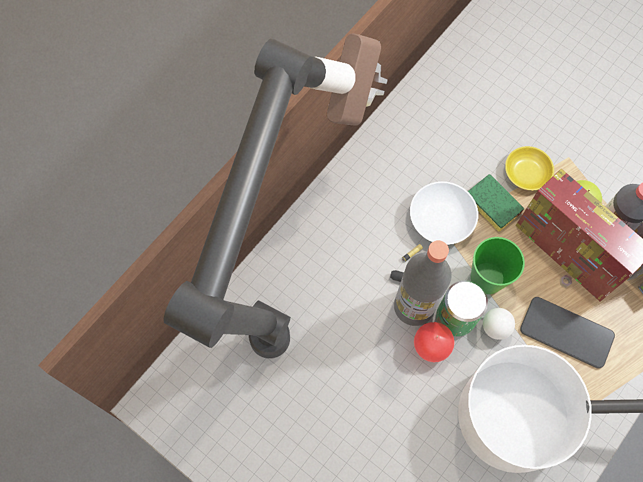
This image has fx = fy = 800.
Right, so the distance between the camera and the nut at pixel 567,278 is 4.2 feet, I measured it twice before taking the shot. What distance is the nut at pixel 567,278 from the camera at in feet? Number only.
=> 4.2
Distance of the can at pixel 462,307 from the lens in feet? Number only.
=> 3.8
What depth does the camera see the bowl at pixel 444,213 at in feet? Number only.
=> 4.3
